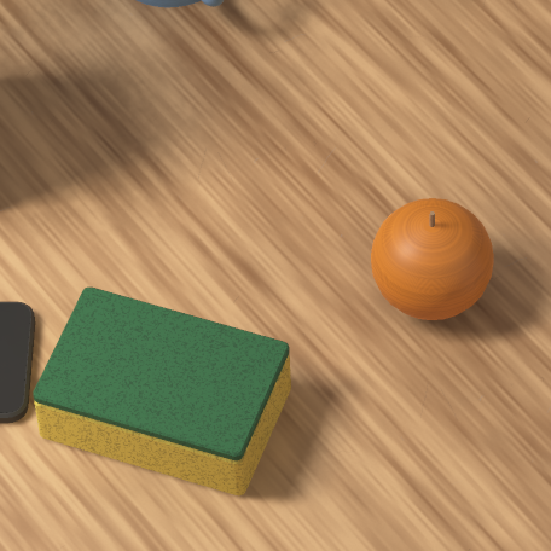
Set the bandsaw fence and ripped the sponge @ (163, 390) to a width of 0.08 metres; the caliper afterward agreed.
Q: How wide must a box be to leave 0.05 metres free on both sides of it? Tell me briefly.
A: That comes to 0.18 metres.
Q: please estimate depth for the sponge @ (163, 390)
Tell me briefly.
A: The camera is 1.74 metres from the sponge @ (163, 390).
